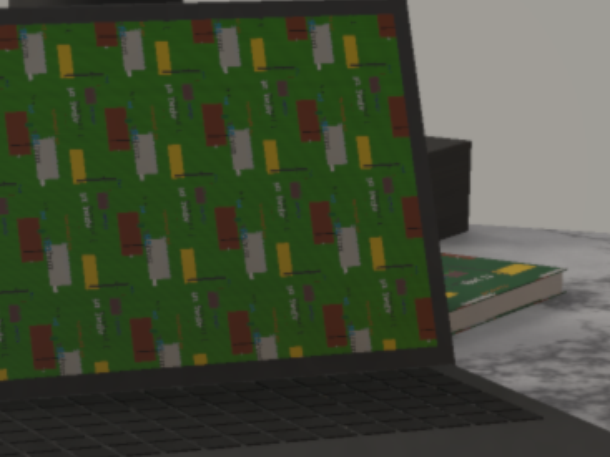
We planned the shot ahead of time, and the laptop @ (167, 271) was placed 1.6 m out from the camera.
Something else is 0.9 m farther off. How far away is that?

2.5 m.

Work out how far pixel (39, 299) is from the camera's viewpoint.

Approximately 1.6 m.

